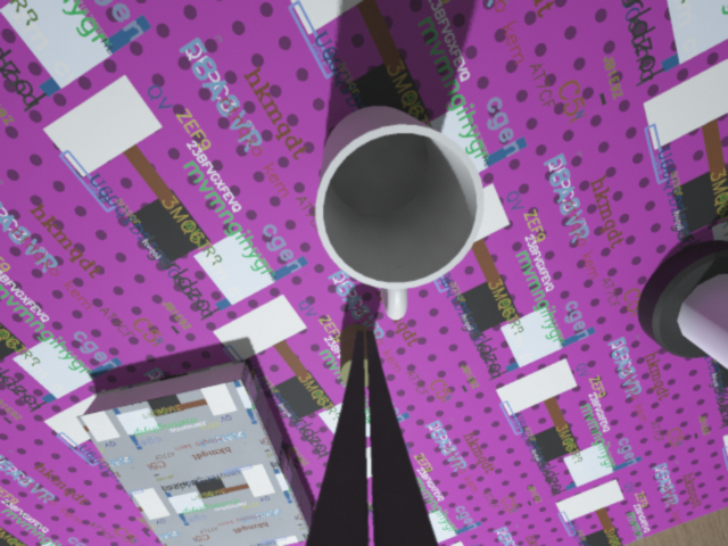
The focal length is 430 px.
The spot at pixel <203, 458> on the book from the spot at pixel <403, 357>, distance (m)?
0.172
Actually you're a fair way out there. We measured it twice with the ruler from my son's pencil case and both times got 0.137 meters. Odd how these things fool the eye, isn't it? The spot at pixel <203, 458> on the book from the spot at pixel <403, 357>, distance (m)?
0.137
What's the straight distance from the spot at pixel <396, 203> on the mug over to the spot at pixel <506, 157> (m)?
0.06
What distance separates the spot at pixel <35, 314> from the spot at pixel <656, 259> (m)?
0.352
